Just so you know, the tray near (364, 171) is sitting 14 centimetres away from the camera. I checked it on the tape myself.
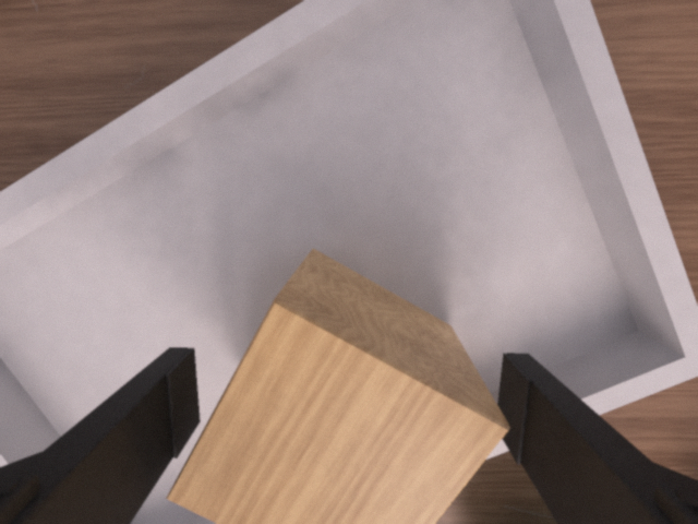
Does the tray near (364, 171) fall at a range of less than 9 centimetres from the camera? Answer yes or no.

no

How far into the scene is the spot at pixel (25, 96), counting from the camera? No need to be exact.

approx. 14 centimetres

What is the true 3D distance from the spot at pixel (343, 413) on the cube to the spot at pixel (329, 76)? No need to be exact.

approx. 11 centimetres

